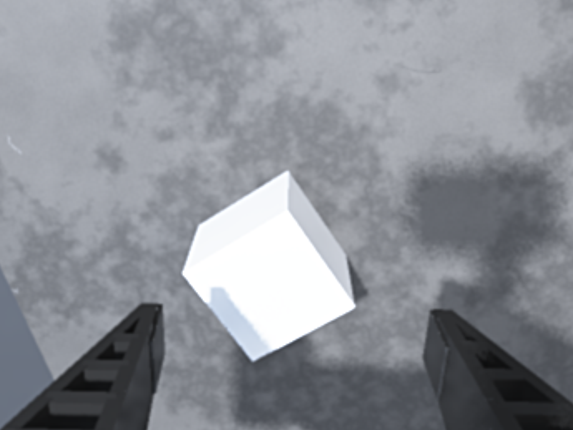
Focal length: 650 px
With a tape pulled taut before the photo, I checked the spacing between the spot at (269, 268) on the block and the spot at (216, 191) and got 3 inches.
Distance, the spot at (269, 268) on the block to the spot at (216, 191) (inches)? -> According to the information above, 3 inches.
